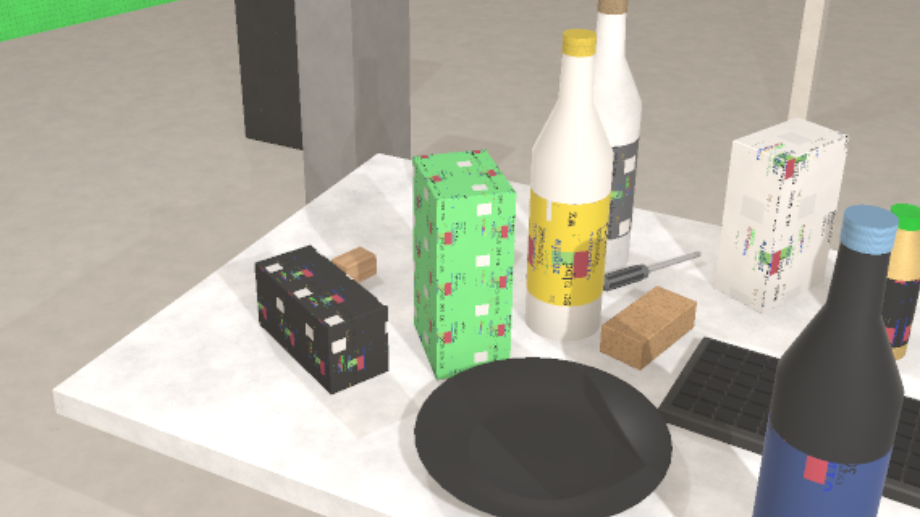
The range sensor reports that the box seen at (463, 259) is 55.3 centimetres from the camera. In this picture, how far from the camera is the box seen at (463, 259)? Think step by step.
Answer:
Distance ≈ 55.3 cm (as stated)
No estimate is needed, so the answer is 55.3 cm.
